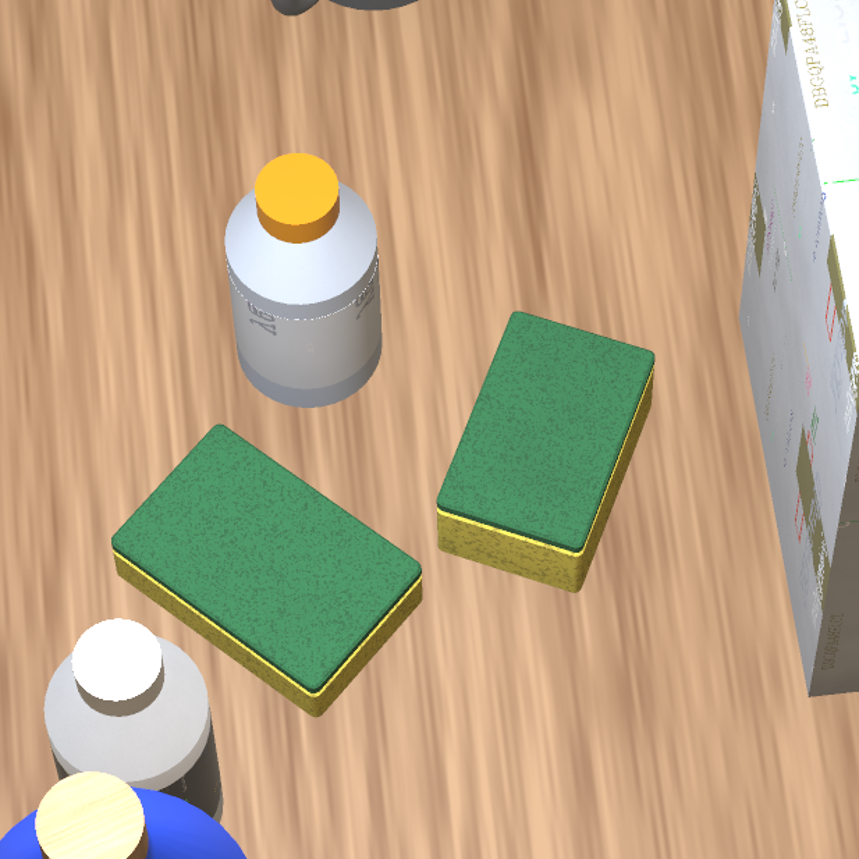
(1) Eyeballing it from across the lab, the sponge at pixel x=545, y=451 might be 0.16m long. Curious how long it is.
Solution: 0.09m.
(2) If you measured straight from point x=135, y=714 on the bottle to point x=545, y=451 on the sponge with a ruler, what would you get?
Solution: 0.21m.
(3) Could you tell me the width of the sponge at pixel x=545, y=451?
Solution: 0.06m.
